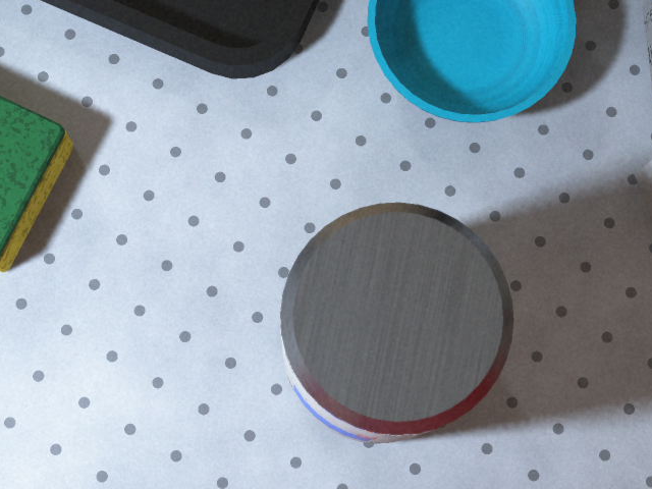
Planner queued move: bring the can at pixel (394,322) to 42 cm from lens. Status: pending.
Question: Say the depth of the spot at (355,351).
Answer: Roughly 41.7 cm from the viewpoint.

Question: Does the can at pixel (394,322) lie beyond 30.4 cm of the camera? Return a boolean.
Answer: True

